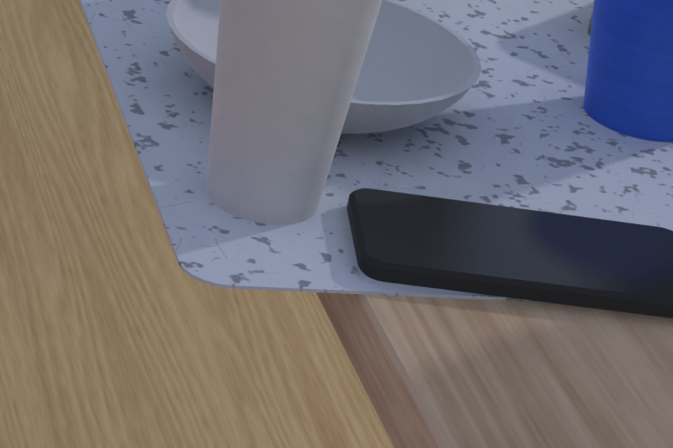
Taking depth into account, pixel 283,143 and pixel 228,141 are 1 inch apart.
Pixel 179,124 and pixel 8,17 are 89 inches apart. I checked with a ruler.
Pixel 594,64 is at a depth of 40 inches.
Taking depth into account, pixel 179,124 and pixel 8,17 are 89 inches apart.
